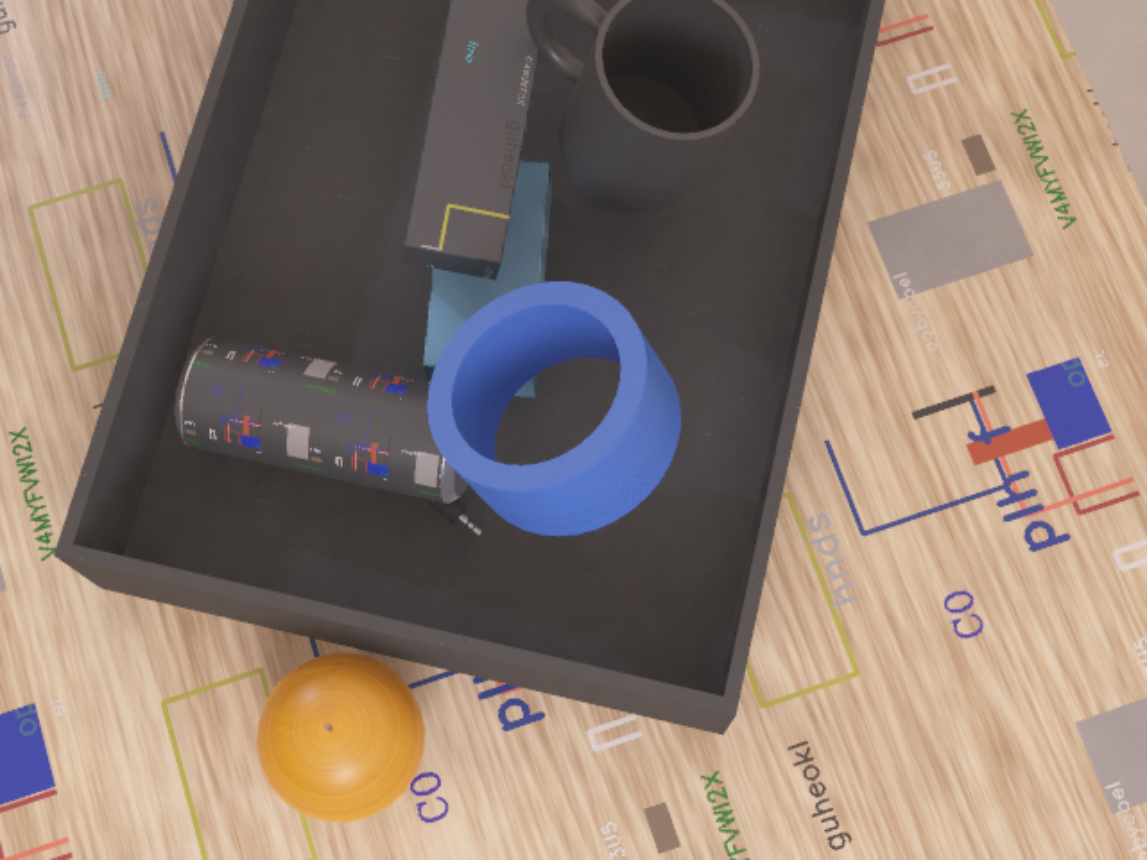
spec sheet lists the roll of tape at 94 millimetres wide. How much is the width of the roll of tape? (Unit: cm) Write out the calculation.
Real size ~ 9.4 cm, as given
So the width is 9.4 cm.
